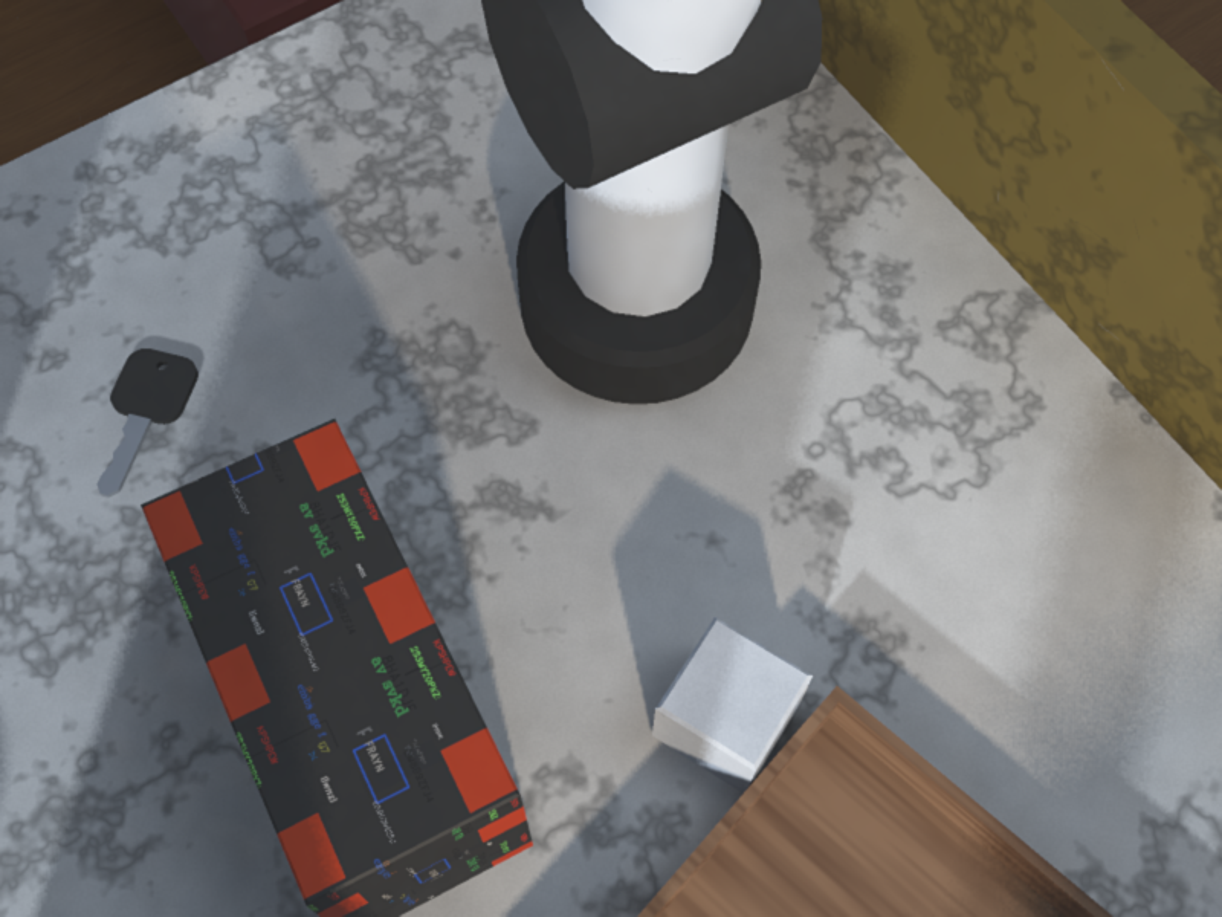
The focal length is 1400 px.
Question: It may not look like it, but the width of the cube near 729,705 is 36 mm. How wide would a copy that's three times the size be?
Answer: That comes to 108 mm.

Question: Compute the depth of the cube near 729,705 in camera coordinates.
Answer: It's 427 mm away.

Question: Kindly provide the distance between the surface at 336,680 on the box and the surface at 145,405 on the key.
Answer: I get 171 mm.

